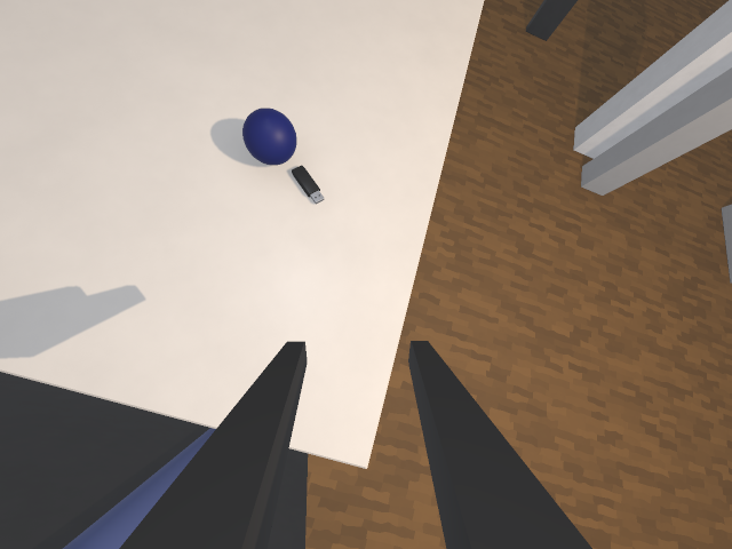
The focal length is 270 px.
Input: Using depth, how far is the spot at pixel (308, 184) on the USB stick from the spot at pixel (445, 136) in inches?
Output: I'd say 8.4 inches.
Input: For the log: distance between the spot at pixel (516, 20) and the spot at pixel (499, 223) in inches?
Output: Estimated: 67.6 inches.
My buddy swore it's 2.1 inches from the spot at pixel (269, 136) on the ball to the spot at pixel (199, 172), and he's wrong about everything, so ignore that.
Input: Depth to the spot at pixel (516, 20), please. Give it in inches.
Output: It's 79.9 inches away.
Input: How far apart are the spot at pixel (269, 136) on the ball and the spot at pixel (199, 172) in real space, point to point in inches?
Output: ~3.8 inches
